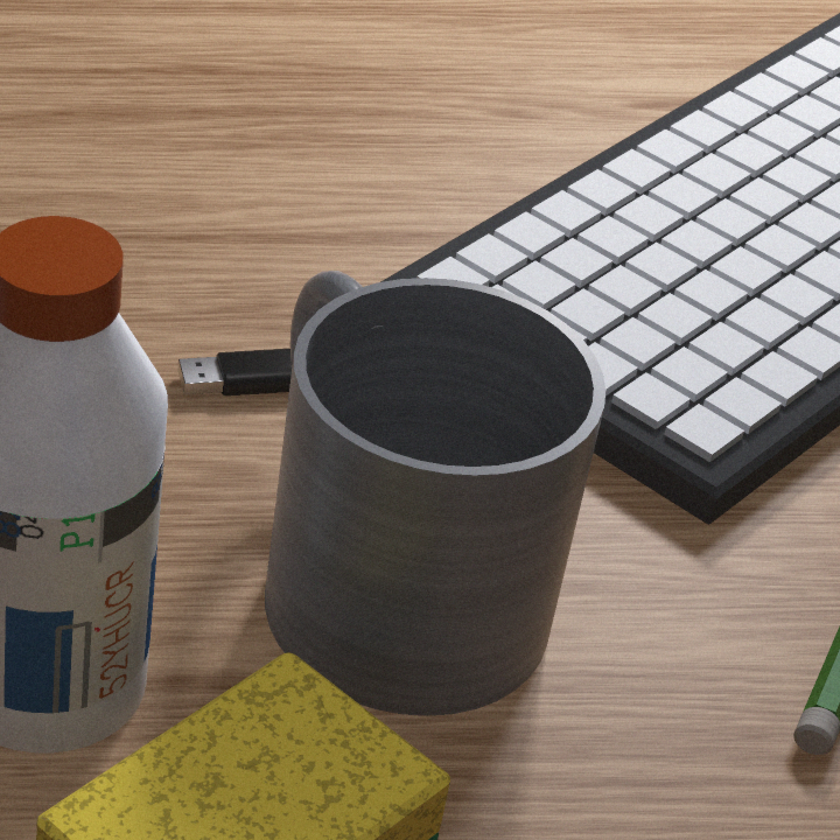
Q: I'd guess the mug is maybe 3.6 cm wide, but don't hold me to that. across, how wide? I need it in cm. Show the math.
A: Depth ≈ 57.2 cm
Edge pixels: (278, 482), (578, 511)
Size in pixels = √((578 − 278)² + (511 − 482)²) = 301 px
Focal length ≈ 2270 px
True size = depth × size in pixels / focal length = 57.2 × 301 / 2270 = 7.6 cm
